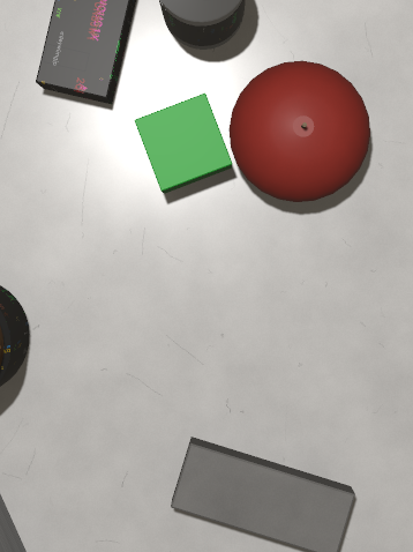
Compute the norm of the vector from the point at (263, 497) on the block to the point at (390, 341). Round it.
Around 12 cm, point to point.

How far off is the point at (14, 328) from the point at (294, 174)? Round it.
Looks like 18 cm.

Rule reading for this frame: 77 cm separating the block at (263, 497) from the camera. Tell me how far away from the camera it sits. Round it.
According to the information above, 77 cm.

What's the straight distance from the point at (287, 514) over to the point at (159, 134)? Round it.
Straight line: 24 cm.

